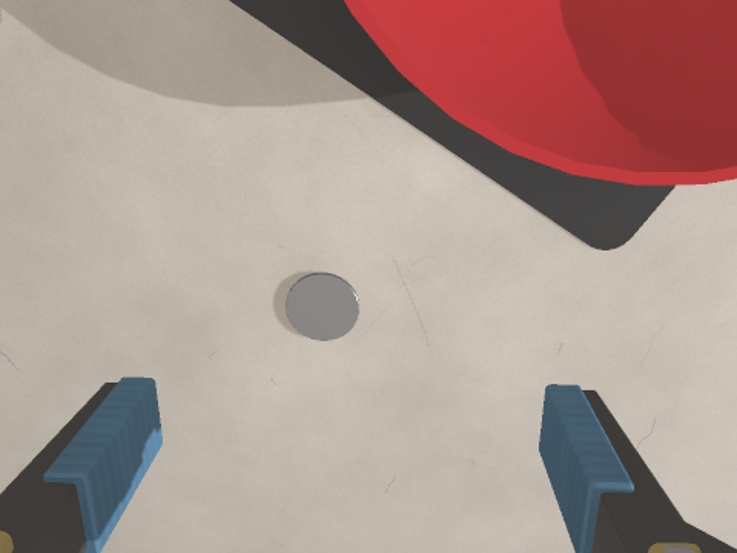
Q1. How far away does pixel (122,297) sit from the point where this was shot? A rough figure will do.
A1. approx. 0.21 metres

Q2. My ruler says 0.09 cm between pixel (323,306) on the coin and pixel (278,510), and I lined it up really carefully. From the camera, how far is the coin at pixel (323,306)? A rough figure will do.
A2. approx. 0.21 metres

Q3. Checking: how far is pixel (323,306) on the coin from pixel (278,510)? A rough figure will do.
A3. It looks closer to 0.09 metres, so I'd double-check that 0.09 cm.

